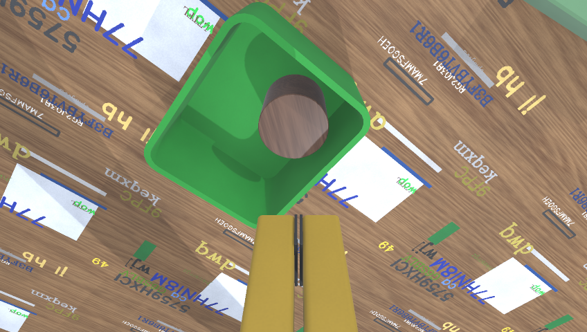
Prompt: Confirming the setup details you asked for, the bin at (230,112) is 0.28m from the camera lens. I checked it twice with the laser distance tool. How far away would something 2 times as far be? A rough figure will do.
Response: 0.56m.

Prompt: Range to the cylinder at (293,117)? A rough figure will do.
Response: About 0.23m.

